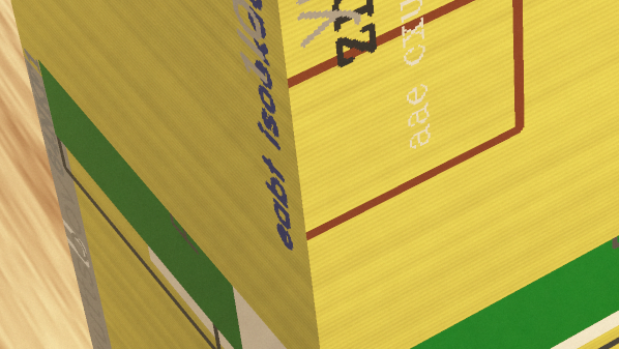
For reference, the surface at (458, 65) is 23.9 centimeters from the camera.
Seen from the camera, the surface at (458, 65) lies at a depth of 23.9 centimeters.
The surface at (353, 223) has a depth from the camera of 24.5 centimeters.
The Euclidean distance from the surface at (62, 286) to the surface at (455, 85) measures 26.6 centimeters.
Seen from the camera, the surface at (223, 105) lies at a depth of 24.7 centimeters.
